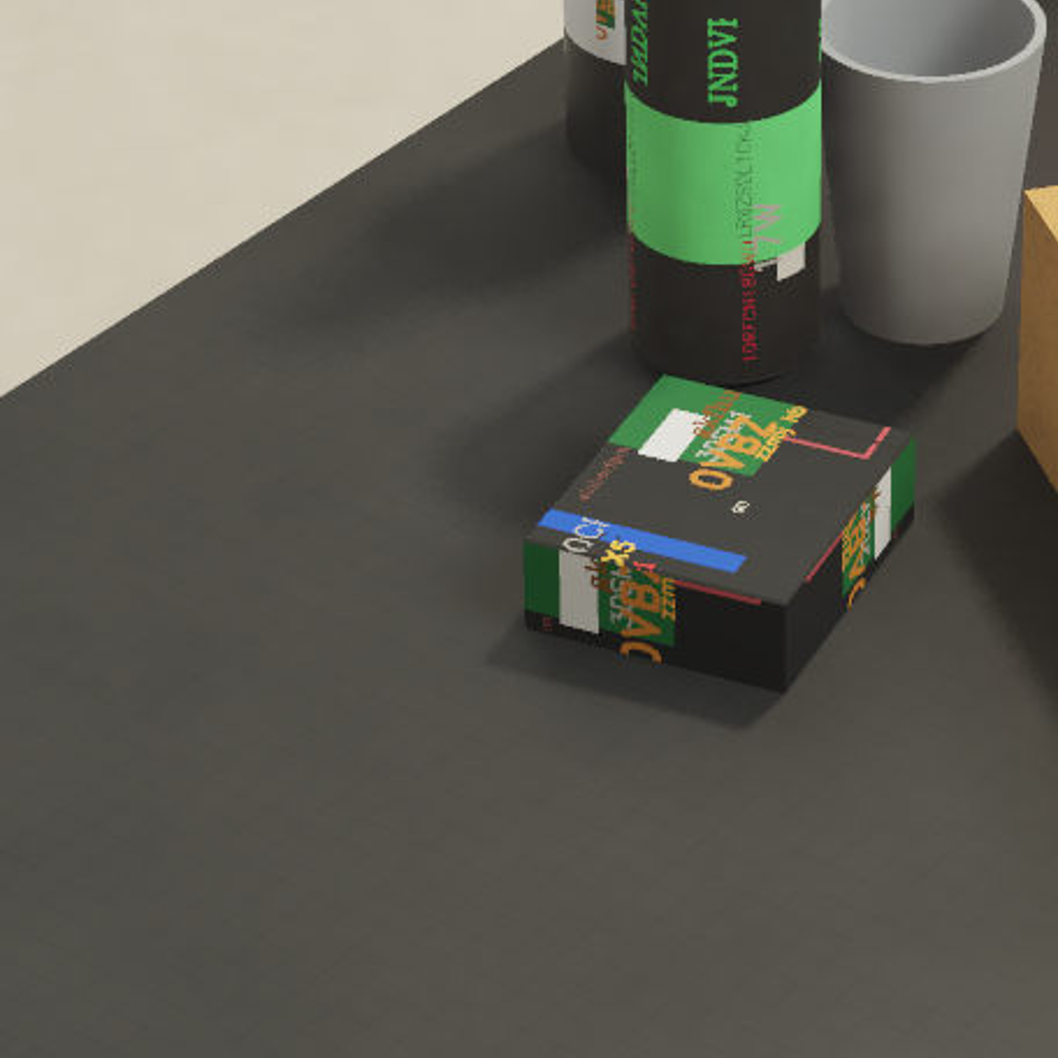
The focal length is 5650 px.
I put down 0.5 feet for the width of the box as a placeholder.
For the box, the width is 0.3 feet.
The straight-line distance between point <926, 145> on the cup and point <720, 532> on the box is 0.5 feet.
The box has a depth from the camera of 4.8 feet.
